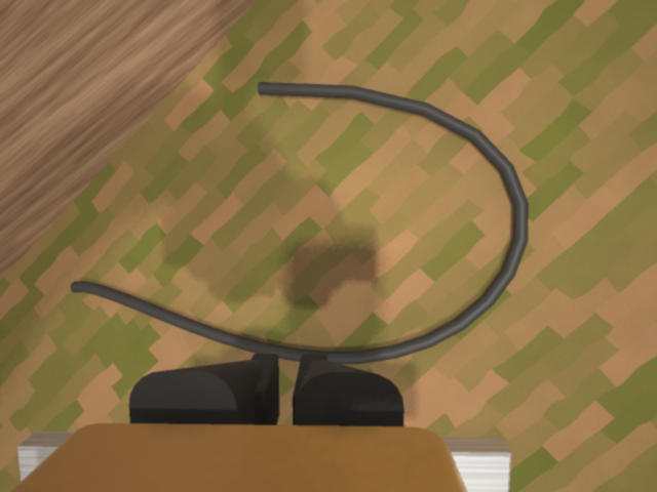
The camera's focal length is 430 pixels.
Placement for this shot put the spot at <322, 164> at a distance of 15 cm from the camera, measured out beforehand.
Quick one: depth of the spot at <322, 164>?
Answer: 15 cm
